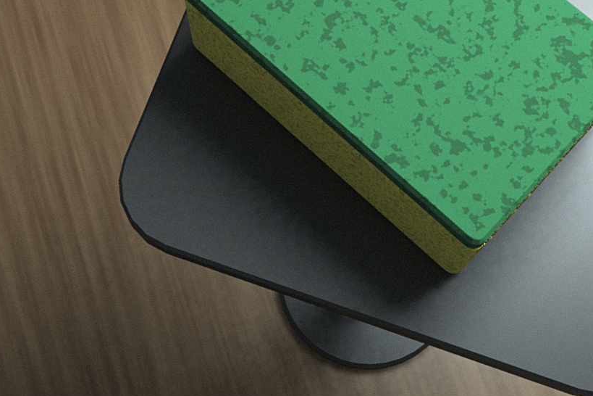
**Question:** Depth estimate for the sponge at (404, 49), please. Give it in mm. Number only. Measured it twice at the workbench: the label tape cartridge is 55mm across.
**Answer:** 255

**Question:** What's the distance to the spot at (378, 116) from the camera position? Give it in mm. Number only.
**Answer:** 251

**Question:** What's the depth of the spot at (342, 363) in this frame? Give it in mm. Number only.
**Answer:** 530

